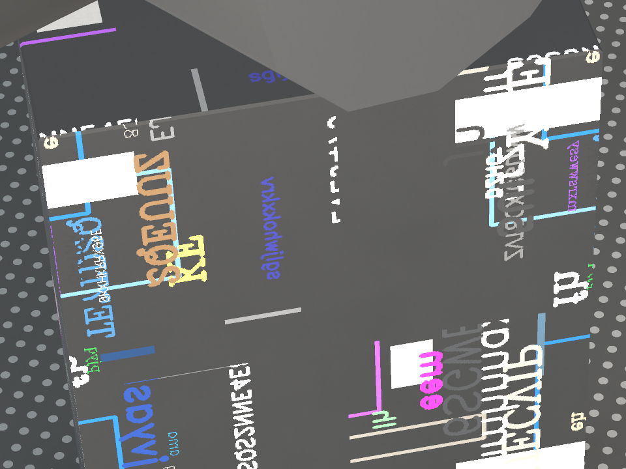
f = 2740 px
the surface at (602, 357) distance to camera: 38.5 in
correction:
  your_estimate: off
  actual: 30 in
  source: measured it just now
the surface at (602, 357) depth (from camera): 30 in
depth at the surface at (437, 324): 25.9 in
